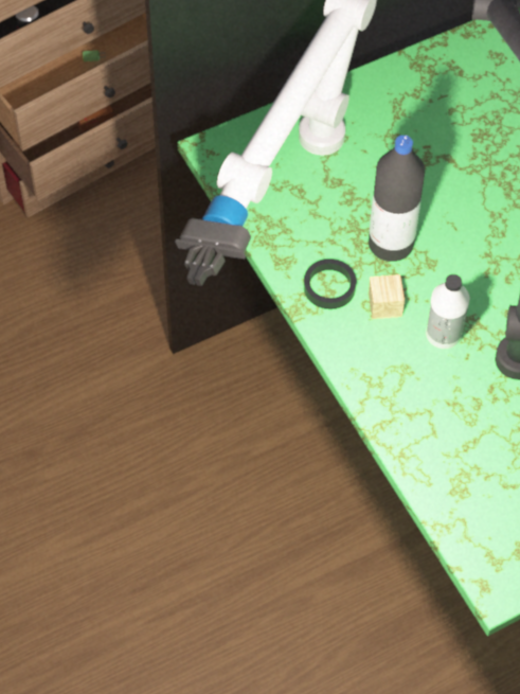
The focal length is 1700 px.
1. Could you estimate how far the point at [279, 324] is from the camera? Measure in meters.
4.22
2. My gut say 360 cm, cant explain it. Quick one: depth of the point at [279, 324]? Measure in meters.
4.22
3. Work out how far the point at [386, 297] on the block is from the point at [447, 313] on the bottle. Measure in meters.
0.14
